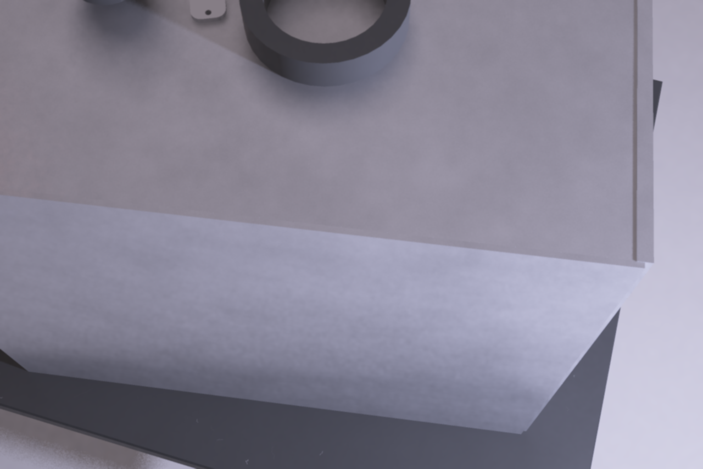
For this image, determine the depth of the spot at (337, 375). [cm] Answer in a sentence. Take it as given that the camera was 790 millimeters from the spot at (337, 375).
That's given as 79 cm.

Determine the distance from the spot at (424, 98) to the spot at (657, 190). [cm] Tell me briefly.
Straight line: 140 cm.

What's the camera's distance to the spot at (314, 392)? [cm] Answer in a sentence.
That's 85.4 cm.

